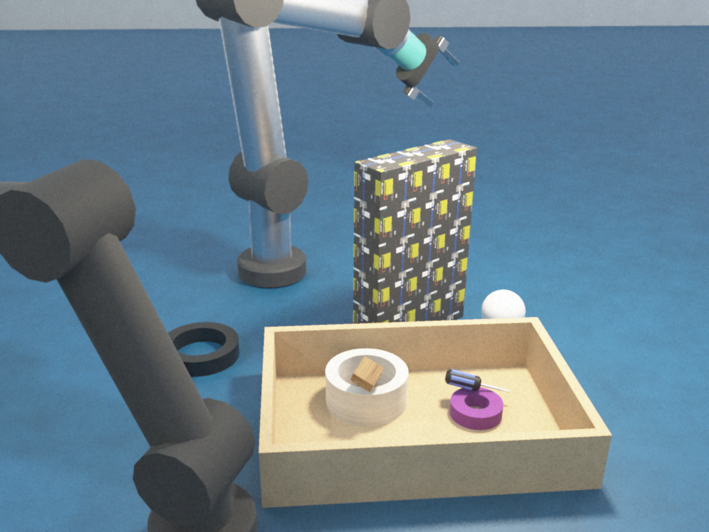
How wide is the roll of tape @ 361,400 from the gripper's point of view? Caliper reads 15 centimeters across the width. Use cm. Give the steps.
Physical span ≈ 15.0 cm, as given
There's nothing to calculate: the width is 15.0 cm.
